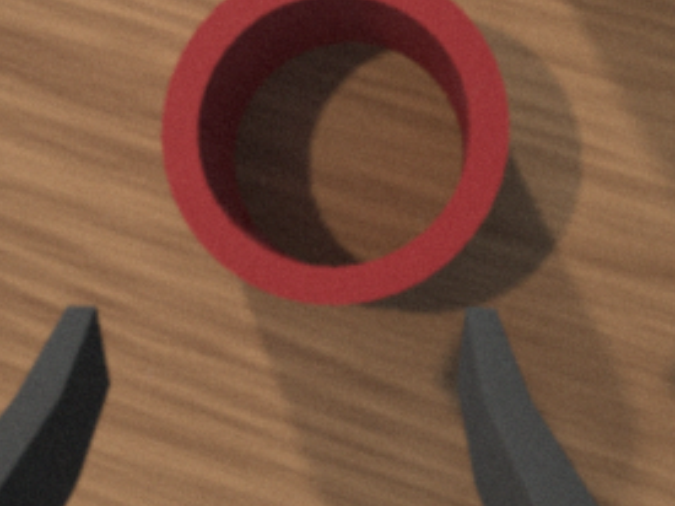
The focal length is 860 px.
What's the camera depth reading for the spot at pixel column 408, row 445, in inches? 11
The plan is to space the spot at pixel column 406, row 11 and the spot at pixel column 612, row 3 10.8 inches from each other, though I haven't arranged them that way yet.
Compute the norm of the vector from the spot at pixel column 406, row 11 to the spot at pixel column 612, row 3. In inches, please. 3.3
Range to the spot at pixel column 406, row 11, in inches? 9.3
